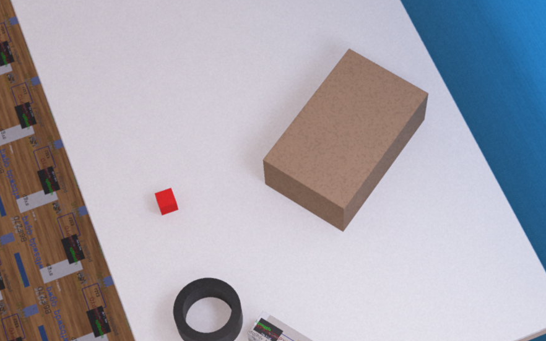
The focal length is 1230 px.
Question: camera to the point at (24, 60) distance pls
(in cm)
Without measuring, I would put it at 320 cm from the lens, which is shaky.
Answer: 310 cm

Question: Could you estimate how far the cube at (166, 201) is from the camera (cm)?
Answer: 202 cm

